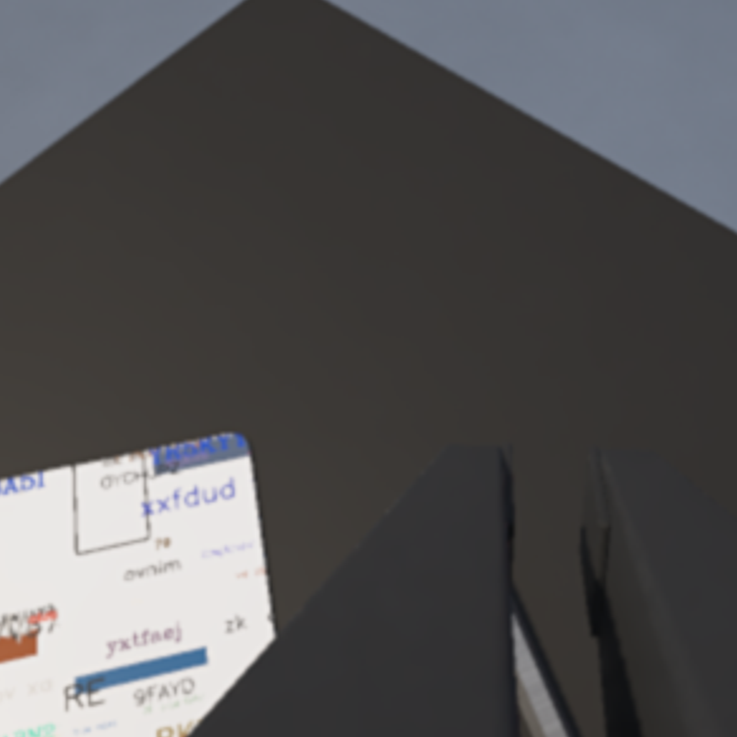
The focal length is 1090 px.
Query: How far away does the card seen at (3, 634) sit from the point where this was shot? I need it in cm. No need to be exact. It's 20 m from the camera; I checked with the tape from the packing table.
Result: I think there's been a mix-up: it looks like 20 centimeters, not 20 m.
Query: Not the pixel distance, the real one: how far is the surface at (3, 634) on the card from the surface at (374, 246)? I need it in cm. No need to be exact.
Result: I get 10 centimeters.
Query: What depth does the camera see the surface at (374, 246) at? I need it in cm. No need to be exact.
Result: Maybe 24 centimeters.
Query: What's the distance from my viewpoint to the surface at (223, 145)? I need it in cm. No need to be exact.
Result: 25 centimeters or so.
